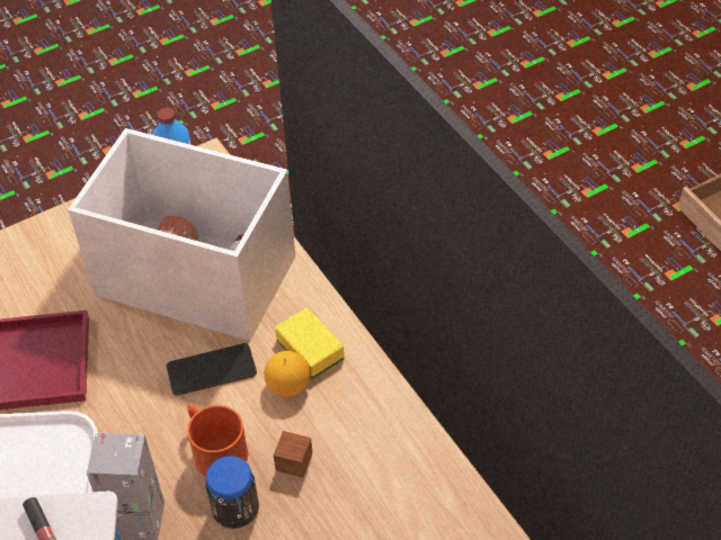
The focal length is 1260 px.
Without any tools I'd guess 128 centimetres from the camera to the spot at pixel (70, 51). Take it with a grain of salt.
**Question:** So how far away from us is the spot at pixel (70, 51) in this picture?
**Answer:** 397 centimetres.

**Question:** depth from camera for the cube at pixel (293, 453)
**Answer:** 193 centimetres.

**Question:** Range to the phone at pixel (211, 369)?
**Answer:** 209 centimetres.

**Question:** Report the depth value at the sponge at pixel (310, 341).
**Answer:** 208 centimetres.

